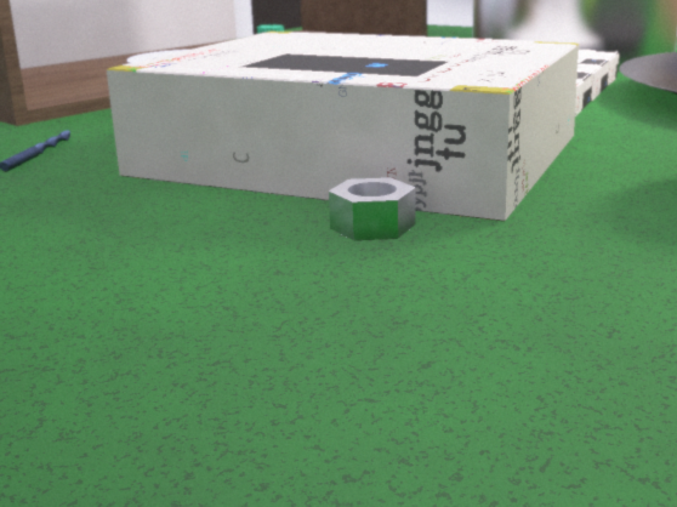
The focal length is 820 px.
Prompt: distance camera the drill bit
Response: About 463 mm.

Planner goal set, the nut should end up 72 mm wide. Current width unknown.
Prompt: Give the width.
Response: 36 mm

